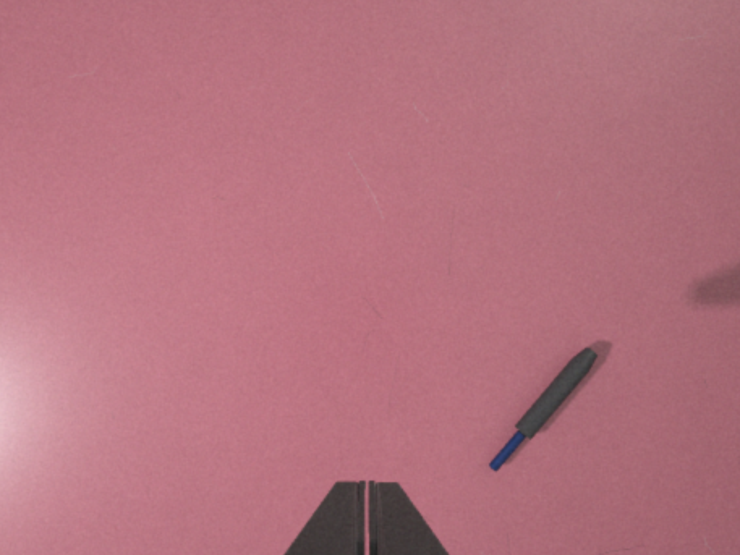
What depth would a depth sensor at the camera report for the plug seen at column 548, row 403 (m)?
0.22 meters

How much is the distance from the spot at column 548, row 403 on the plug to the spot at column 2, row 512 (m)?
0.22 meters

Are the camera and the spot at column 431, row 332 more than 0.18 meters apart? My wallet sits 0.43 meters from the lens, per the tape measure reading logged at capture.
Yep

